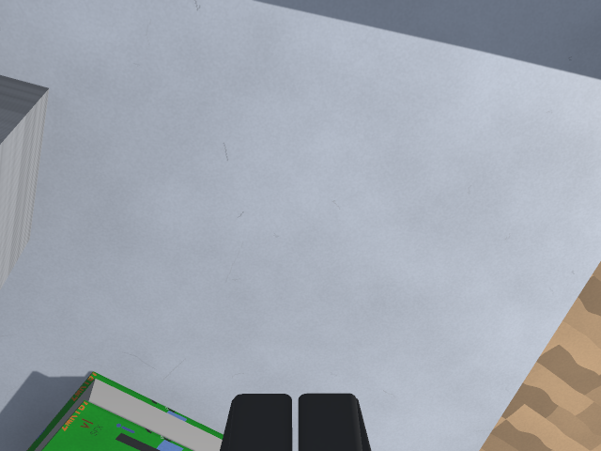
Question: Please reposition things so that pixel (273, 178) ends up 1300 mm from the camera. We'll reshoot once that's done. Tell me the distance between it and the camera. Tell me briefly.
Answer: That's 181 mm.

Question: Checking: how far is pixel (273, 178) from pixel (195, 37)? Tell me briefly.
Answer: Roughly 44 mm.

